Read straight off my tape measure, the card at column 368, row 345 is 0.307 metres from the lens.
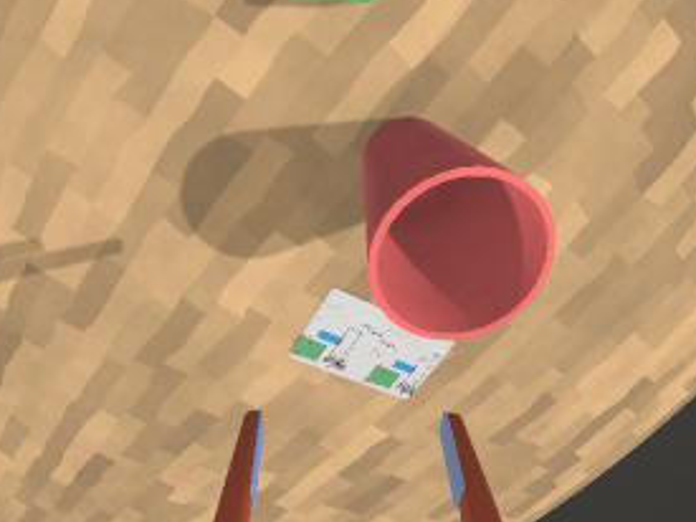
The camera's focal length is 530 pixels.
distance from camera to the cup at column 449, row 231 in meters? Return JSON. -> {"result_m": 0.232}
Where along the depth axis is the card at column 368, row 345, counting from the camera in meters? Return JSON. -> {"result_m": 0.307}
